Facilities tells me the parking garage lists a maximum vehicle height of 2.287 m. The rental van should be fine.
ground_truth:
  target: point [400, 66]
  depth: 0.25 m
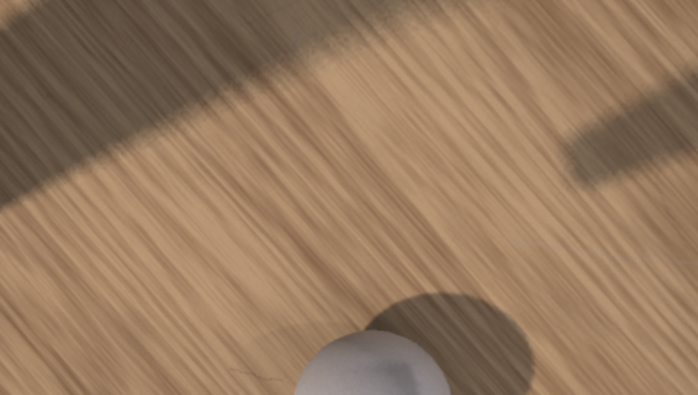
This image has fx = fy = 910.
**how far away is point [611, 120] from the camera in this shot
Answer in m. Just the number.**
0.236

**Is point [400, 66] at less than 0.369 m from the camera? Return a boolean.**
True

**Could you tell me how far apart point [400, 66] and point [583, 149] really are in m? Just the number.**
0.055

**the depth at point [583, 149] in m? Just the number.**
0.24

